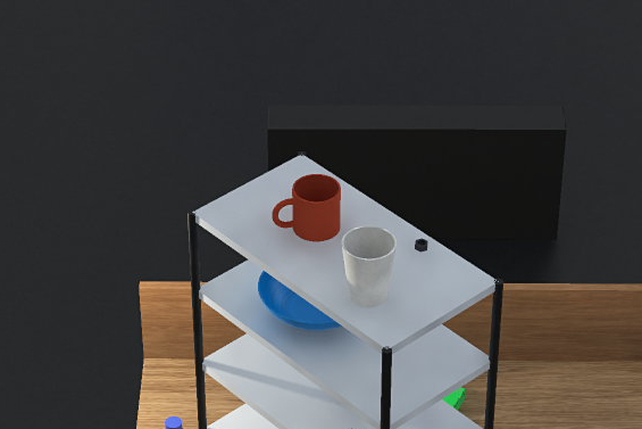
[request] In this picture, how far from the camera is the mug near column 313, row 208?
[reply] I'd say 325cm.
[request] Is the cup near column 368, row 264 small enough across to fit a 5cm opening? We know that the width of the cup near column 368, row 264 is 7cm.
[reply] no
